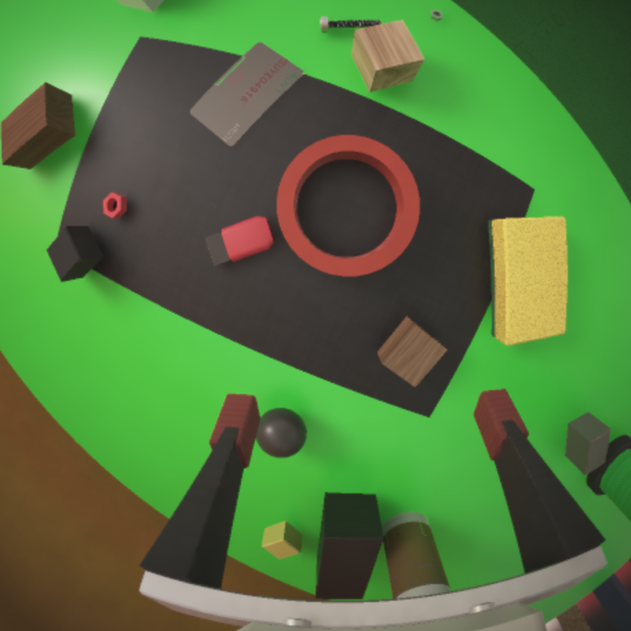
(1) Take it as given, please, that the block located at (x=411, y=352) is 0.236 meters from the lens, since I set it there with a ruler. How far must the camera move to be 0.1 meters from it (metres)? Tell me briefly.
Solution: Going by the figure you gave, it's 0.136 meters.
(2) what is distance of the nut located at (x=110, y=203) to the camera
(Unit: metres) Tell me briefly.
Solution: That's 0.238 meters.
